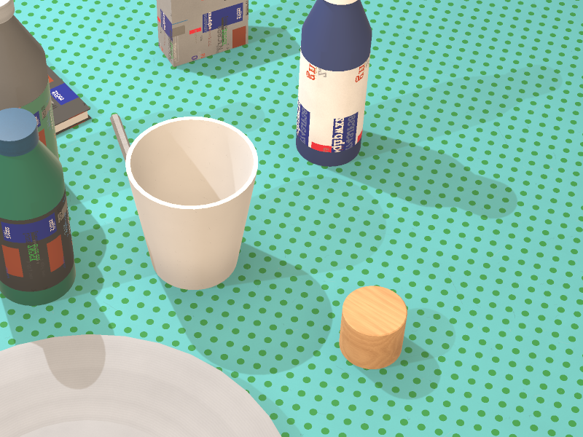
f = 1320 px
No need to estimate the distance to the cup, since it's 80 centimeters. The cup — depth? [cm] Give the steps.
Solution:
Distance: about 80.0 cm, as given
Answer: 80.0 cm
